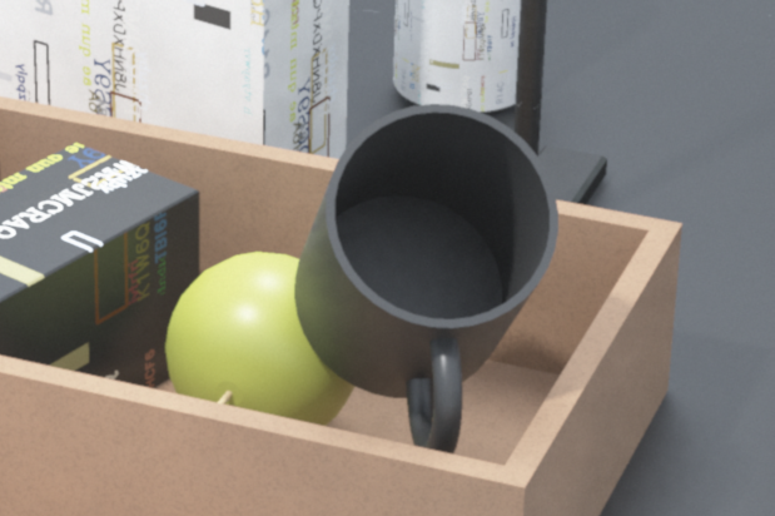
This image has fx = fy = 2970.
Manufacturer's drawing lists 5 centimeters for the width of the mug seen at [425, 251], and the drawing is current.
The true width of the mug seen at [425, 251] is 5 centimeters.
